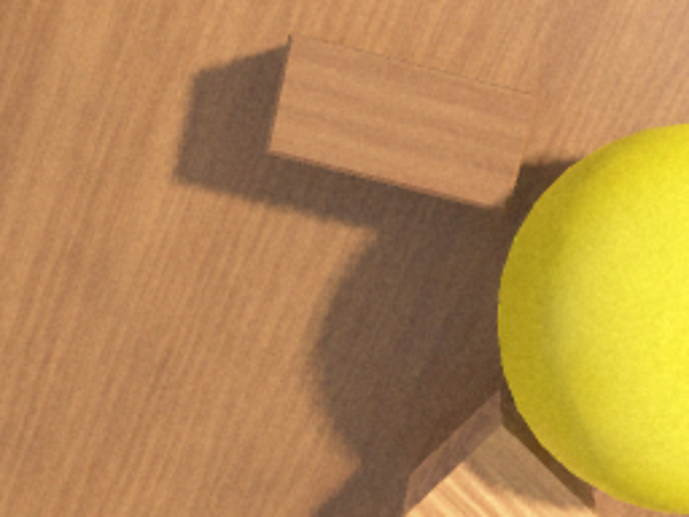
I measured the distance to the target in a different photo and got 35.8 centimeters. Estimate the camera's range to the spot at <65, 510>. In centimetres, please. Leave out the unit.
28
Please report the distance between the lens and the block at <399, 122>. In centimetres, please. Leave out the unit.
22.9
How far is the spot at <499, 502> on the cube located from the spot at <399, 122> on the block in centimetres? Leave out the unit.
7.6
